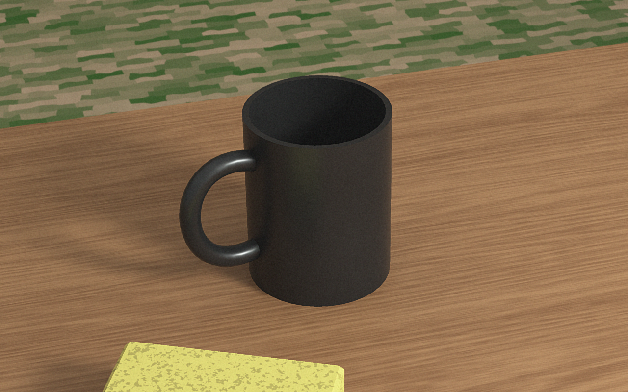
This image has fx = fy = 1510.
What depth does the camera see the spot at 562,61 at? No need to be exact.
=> Approximately 92 cm.
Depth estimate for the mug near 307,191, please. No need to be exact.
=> Approximately 68 cm.
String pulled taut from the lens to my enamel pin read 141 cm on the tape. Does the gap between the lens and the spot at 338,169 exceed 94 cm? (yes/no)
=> No.
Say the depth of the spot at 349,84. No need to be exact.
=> Approximately 72 cm.
